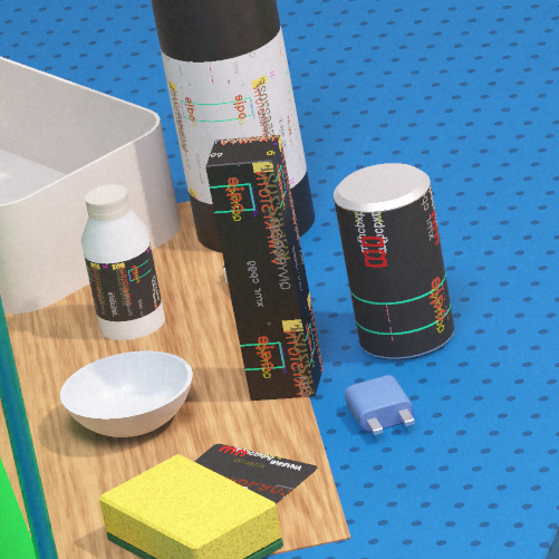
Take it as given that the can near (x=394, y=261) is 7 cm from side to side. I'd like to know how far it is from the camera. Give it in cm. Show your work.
True size: about 7.0 cm (your figure)
Edges: (348, 269), (441, 254)
Size in pixels = sqrt((441 - 348)^2 + (269 - 254)^2) = 94 px
Focal length: about 4380 px
Distance = focal length * true size / size in pixels = 4380 * 7.0 / 94 = 326.2 cm
